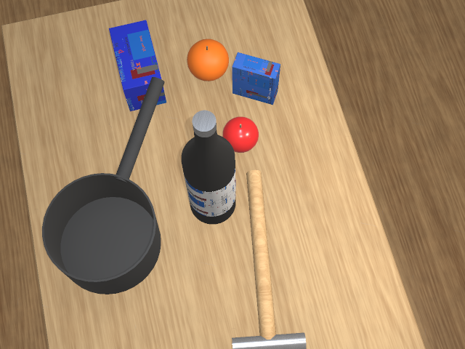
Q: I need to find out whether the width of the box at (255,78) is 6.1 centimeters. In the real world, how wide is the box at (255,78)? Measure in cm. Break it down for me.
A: Depth ~ 114.0 cm
Edge pixels: (232, 72), (277, 84)
Size in the image = sqrt((277 - 232)**2 + (84 - 72)**2) = 47 px
Focal length ~ 690 px
True size = depth * size in the image / focal length = 114.0 * 47 / 690 = 7.8 cm
